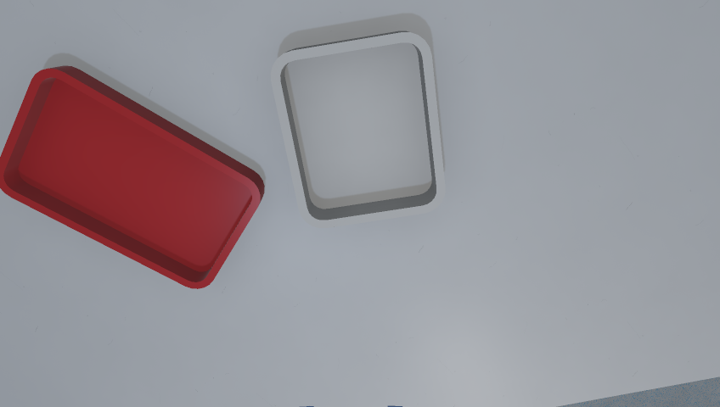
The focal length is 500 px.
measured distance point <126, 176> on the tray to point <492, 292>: 30.4 cm
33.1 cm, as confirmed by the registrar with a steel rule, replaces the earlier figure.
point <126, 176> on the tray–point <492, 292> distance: 33.1 cm
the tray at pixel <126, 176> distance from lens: 40.8 cm
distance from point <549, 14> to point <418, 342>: 30.4 cm
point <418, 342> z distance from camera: 47.3 cm
